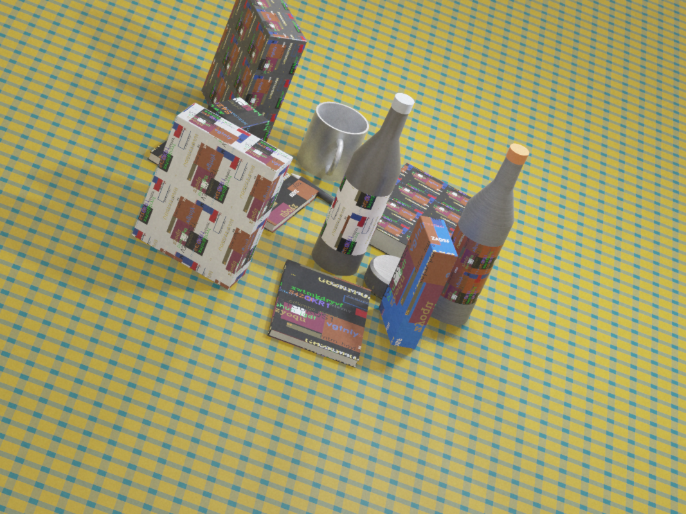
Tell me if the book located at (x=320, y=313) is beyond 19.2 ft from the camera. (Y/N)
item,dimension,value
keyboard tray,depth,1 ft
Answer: N.
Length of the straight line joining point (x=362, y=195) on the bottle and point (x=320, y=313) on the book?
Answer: 0.6 ft.
